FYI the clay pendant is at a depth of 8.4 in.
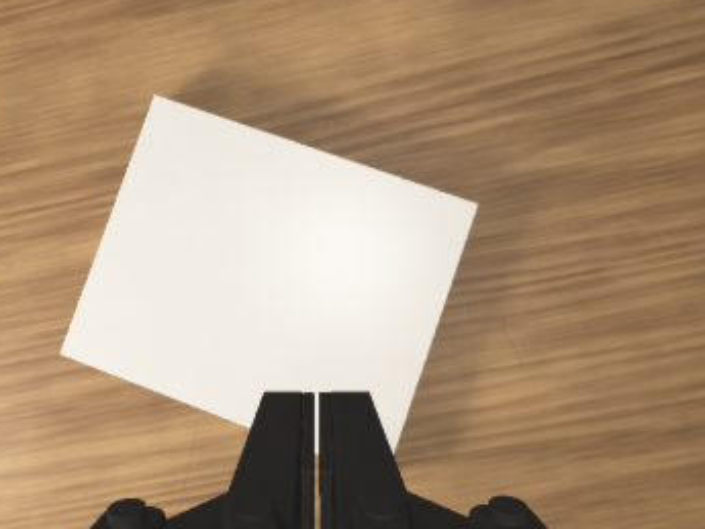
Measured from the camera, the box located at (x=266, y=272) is 16.4 in away.
